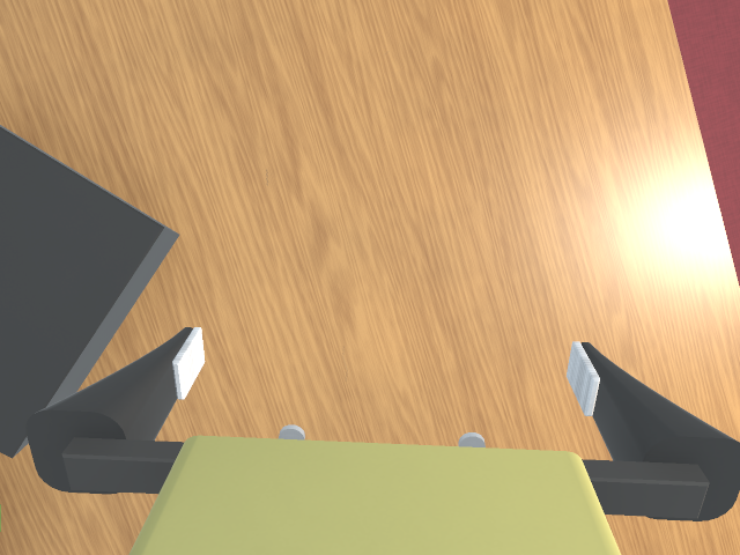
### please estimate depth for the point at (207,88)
30 cm.

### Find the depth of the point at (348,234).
31.9 cm.

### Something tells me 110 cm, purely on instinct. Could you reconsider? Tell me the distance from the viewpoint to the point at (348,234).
31.9 cm.

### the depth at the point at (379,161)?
32.2 cm.

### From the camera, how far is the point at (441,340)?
33.4 cm.

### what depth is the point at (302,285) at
31.5 cm.

